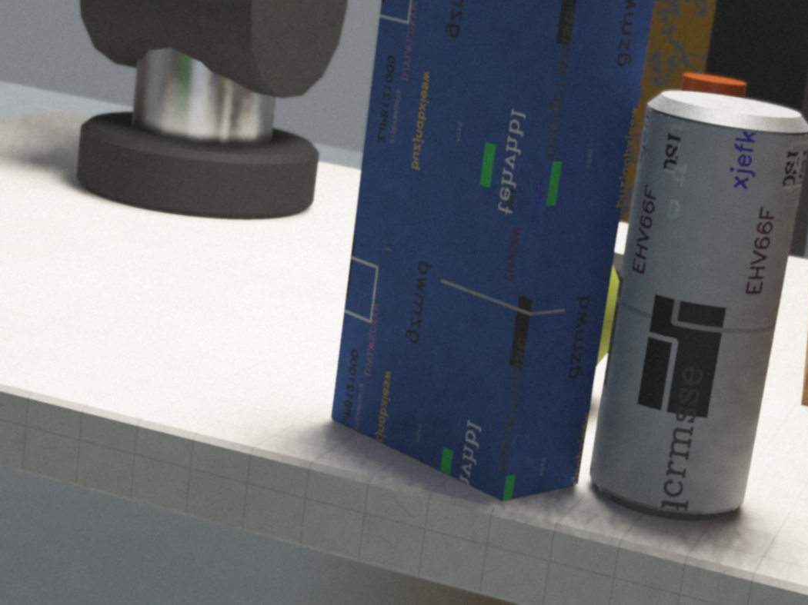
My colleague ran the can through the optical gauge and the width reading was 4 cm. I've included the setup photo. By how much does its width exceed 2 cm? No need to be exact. 2 cm
